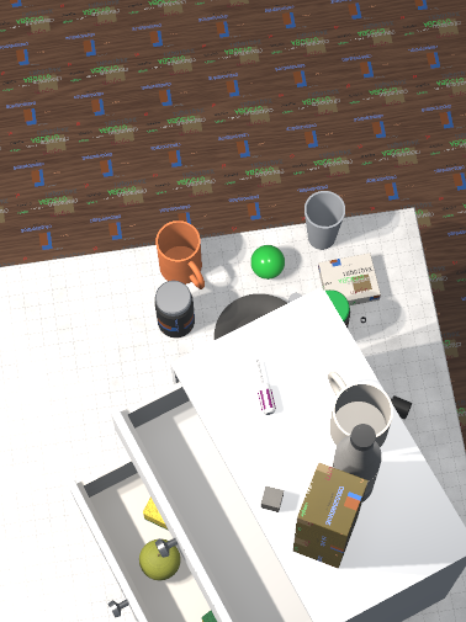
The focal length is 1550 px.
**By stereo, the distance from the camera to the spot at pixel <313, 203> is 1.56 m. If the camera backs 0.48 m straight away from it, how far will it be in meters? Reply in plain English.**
It works out to 2.04 m.

